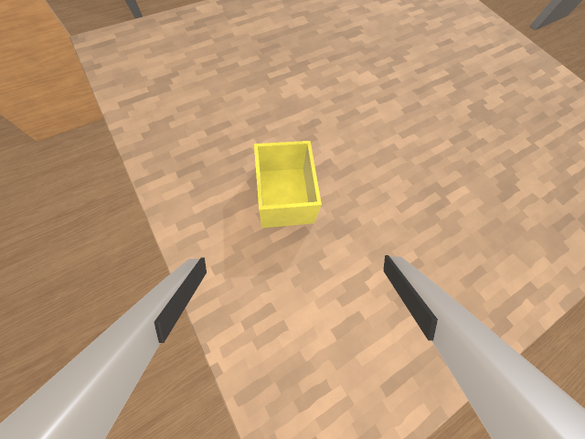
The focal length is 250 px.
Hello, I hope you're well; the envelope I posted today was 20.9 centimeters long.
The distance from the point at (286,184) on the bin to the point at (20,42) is 136.3 centimeters.
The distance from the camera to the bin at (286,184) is 42.3 centimeters.
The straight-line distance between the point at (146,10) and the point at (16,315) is 199.5 centimeters.
